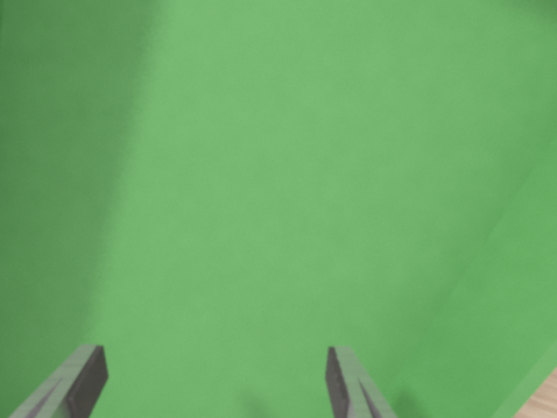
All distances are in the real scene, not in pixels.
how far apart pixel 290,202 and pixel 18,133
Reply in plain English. Roughly 10.4 cm.
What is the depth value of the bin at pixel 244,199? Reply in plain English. Approximately 14.4 cm.
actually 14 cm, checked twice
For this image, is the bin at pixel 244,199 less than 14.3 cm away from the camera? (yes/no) Yes
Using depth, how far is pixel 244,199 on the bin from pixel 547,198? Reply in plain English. Straight line: 10.7 cm.
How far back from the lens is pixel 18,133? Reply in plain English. 12.5 cm.
